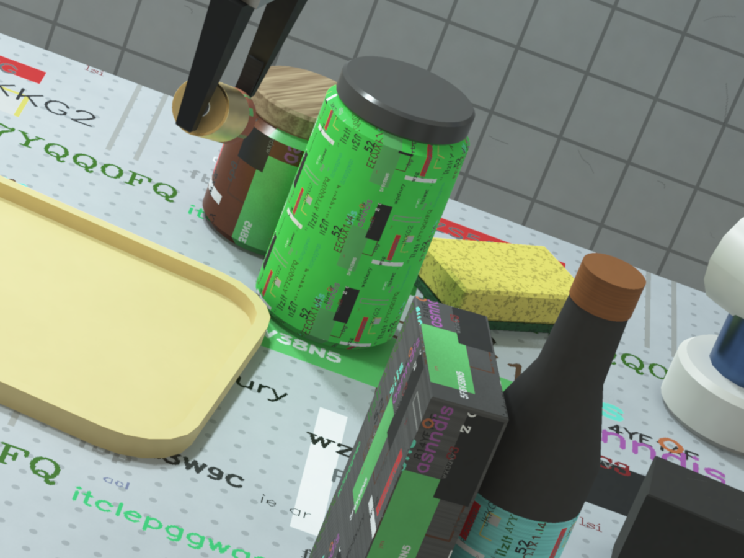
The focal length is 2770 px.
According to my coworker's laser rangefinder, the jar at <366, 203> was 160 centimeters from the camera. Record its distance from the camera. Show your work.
Depth = 160.0 cm (given)
So the depth is 160.0 cm.
